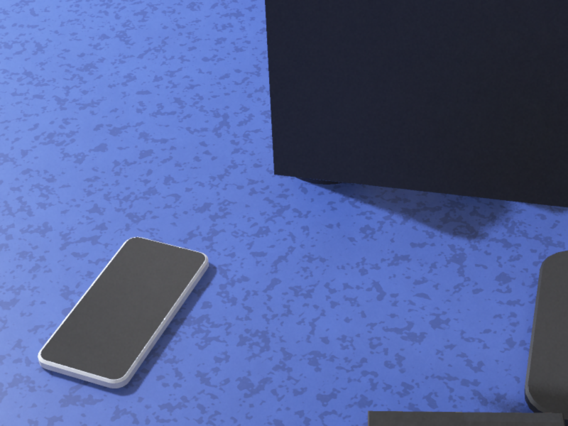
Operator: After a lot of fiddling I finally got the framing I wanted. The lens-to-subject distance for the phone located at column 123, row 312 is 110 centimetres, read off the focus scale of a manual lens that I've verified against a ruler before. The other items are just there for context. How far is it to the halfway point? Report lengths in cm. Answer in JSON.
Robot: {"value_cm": 55}
